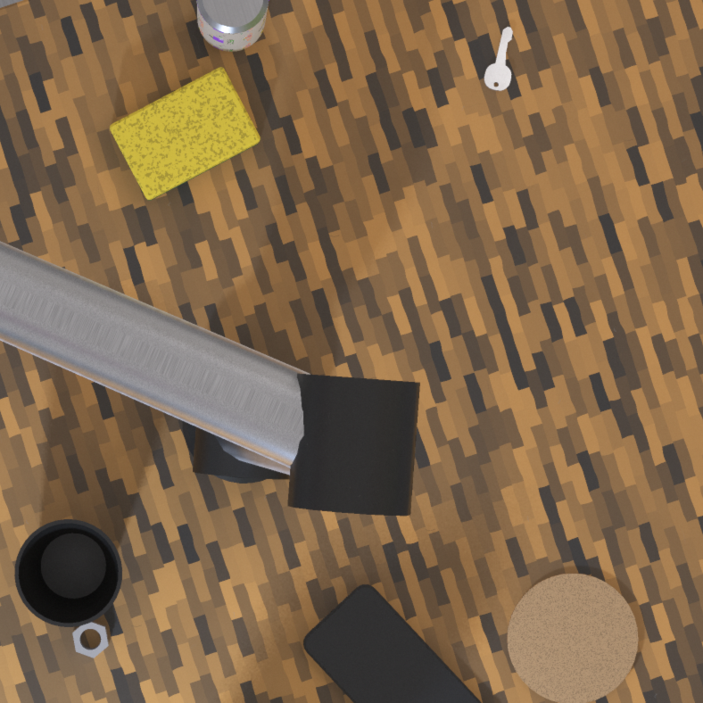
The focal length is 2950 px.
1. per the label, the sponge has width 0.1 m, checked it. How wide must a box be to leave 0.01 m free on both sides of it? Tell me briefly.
Going by the figure you gave, it's 0.12 m.
